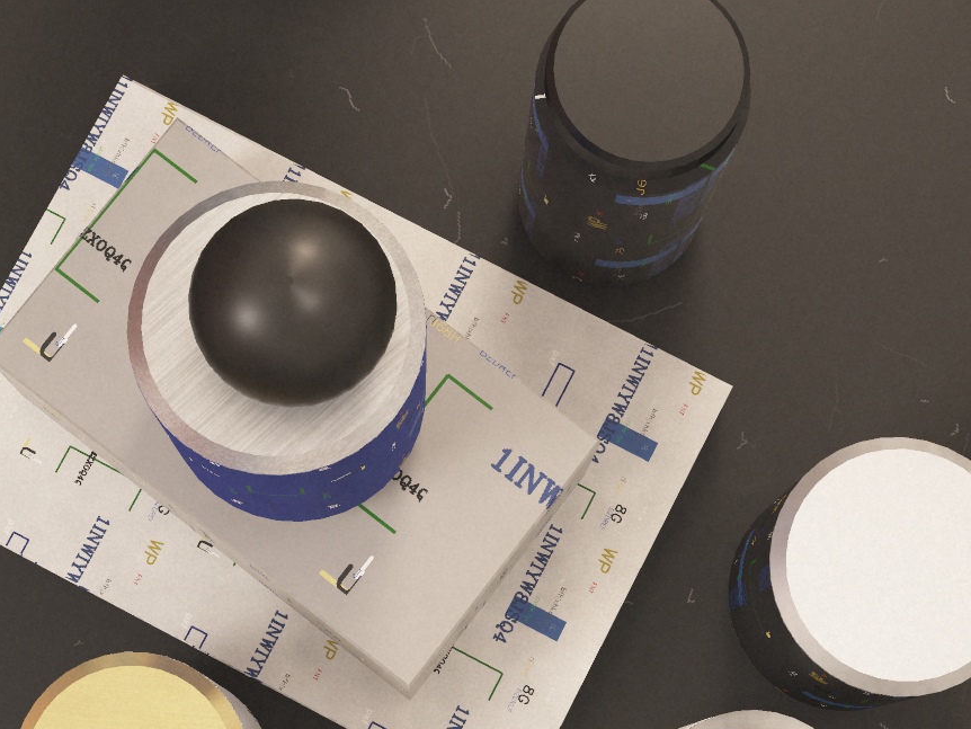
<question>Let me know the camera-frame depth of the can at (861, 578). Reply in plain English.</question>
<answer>731 mm or so.</answer>
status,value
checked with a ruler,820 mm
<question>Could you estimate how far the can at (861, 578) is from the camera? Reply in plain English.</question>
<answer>Based on your figure, 820 mm.</answer>
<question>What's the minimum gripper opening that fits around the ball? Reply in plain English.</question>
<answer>54 mm</answer>
